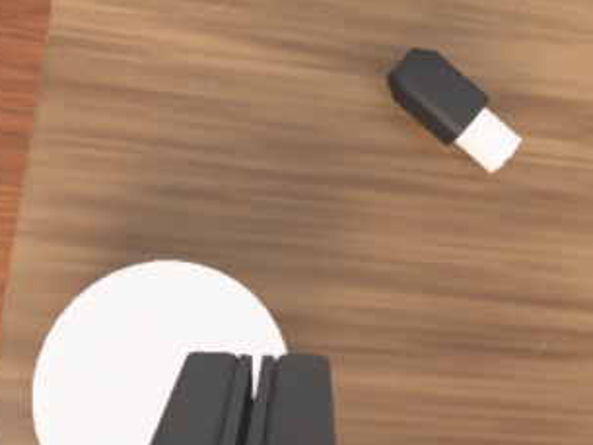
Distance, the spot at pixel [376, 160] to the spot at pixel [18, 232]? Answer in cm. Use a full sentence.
The 3D distance between the spot at pixel [376, 160] and the spot at pixel [18, 232] comes to 10.3 centimeters.
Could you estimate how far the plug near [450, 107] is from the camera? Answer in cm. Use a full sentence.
Relative to the camera, the plug near [450, 107] sits at a depth of 25.1 centimeters.
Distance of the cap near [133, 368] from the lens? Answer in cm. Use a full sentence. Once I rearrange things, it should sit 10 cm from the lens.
The distance from the camera to the cap near [133, 368] is 21 centimeters.
